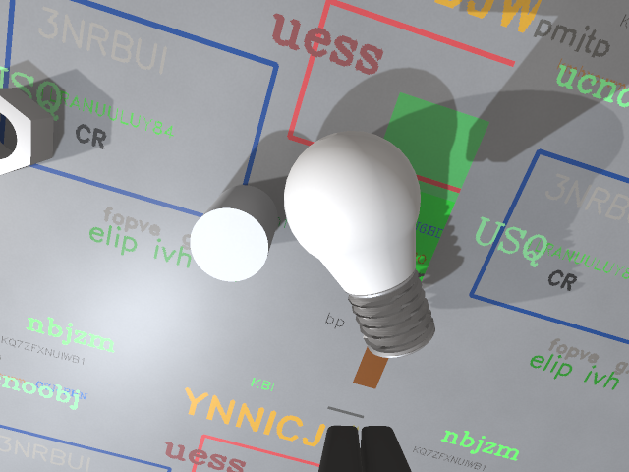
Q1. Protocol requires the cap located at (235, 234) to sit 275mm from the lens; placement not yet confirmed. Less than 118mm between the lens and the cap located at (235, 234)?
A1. No

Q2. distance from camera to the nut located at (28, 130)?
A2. Roughly 151mm

